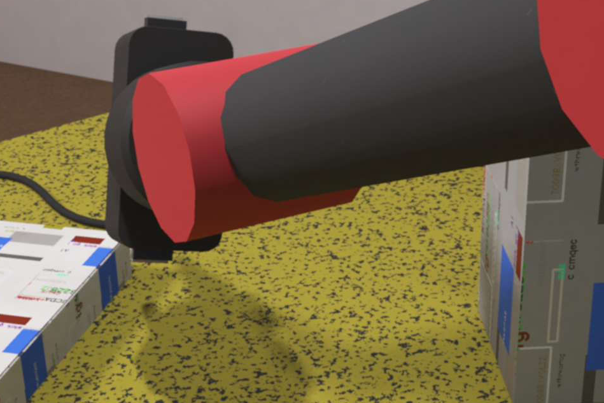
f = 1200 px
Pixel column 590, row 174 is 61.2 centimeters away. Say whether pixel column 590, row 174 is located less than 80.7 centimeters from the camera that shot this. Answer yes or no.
yes

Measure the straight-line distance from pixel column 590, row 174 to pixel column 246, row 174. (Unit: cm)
about 22.7 centimeters

